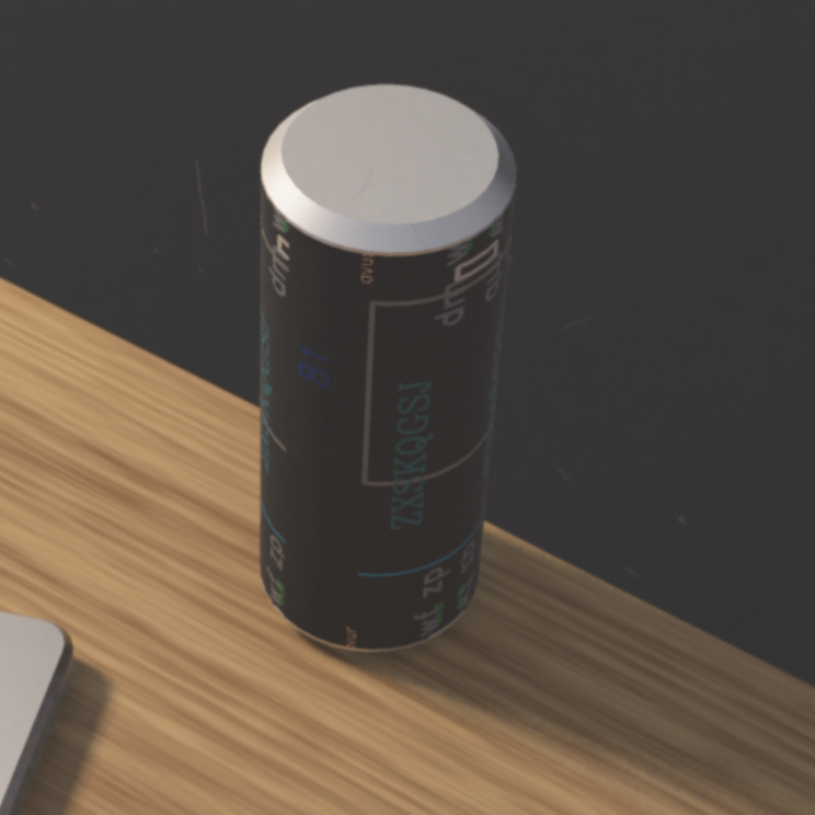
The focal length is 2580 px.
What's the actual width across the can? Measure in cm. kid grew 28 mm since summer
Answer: About 5.2 centimeters.
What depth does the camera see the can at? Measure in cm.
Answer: About 54 centimeters.
